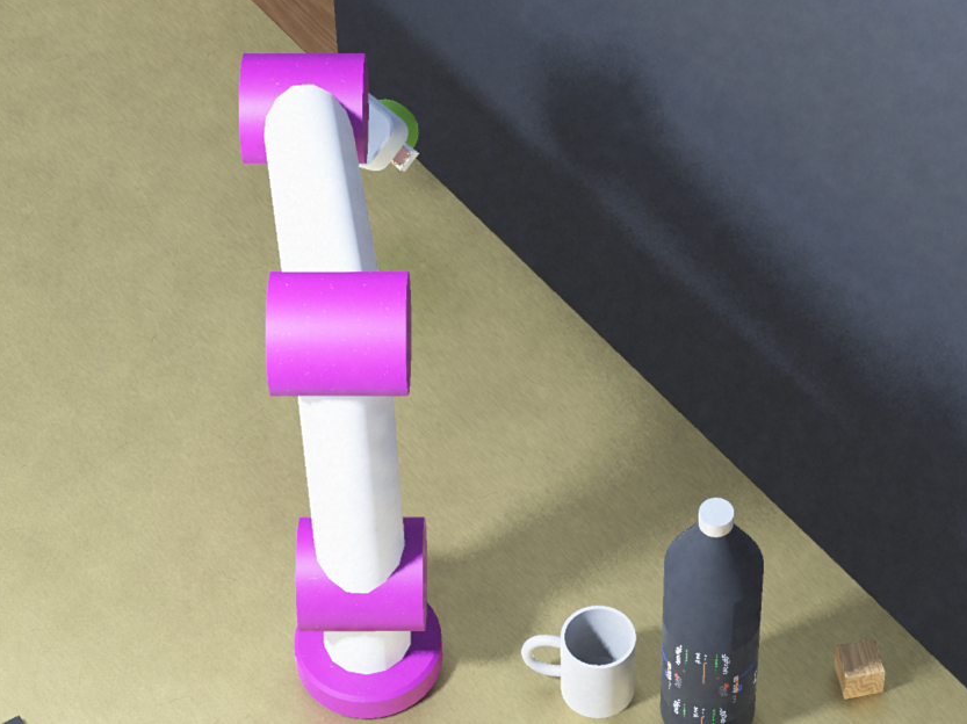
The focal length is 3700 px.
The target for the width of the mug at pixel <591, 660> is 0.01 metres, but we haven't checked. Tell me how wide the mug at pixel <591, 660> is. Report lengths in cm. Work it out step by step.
Distance ≈ 340.5 cm
Opposite edges: (563, 627), (631, 695)
Size in pixels = √((631 - 563)² + (695 - 627)²) = 96 px
Actual size = distance · size in pixels / focal length = 340.5 · 96 / 3700 = 8.8 cm
